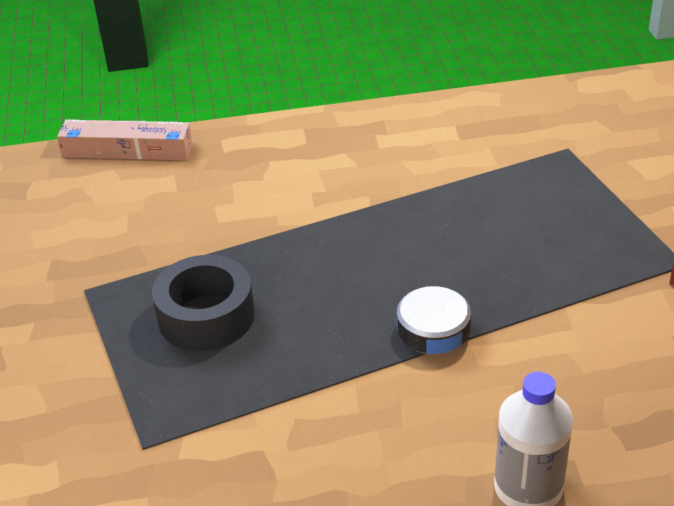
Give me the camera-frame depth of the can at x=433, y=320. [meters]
1.267 meters.

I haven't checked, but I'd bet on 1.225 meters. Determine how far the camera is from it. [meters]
1.267 meters.

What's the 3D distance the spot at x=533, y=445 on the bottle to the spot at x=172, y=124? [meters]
0.784 meters.

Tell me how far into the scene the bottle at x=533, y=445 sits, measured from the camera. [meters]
1.04 meters.

